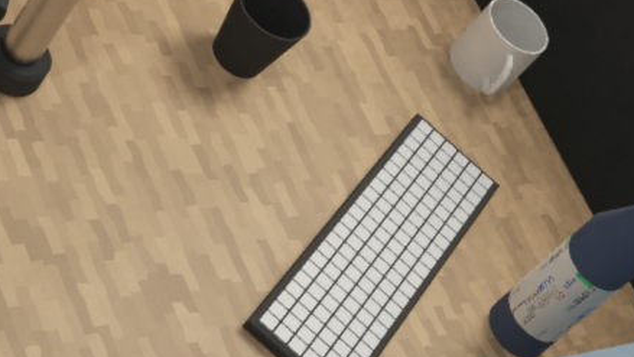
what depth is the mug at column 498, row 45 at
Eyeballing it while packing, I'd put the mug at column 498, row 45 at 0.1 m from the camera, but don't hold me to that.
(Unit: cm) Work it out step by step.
Actual span: about 12.4 cm
Endpoints: (463, 79), (532, 11)
Span in the image = sqrt((532 - 463)^2 + (79 - 11)^2) = 97 px
Focal length: about 1810 px
Depth = focal length * actual span / span in the image = 1810 * 12.4 / 97 = 231.4 cm
